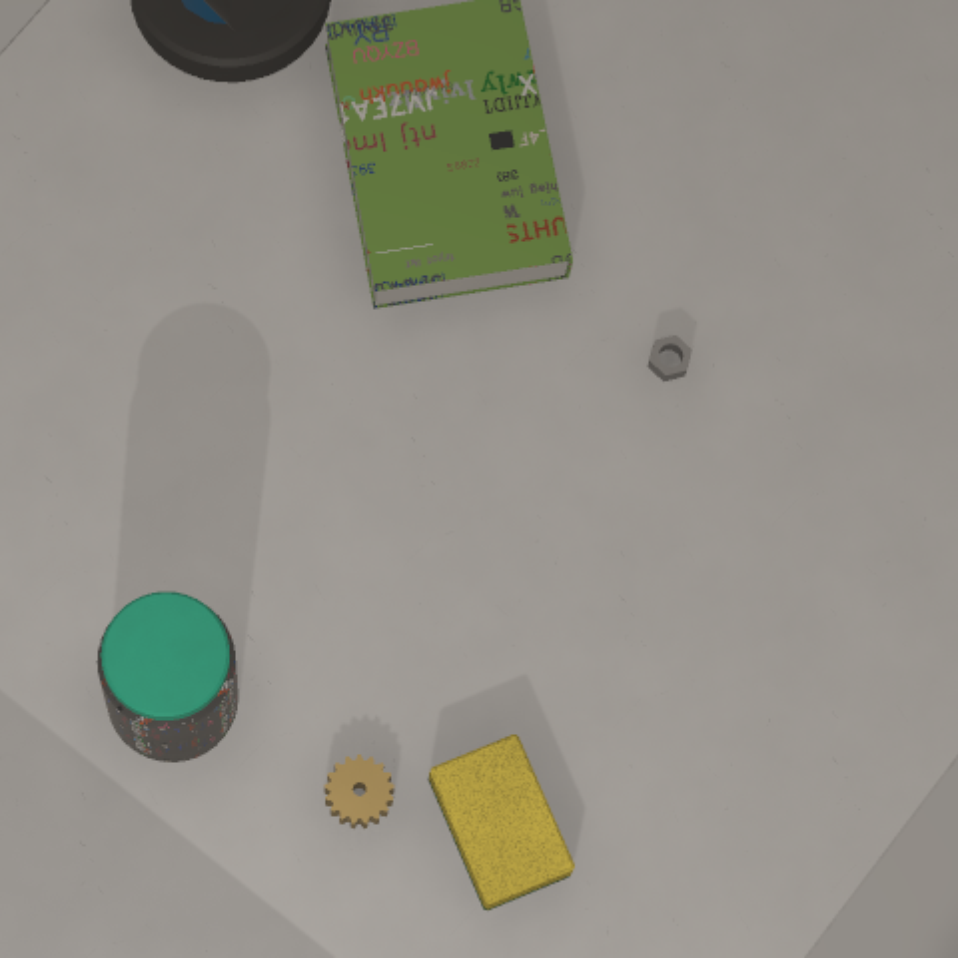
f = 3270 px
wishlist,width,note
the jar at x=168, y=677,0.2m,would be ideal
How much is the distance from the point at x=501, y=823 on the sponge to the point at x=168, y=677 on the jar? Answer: about 0.24m
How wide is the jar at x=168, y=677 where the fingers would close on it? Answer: about 0.08m
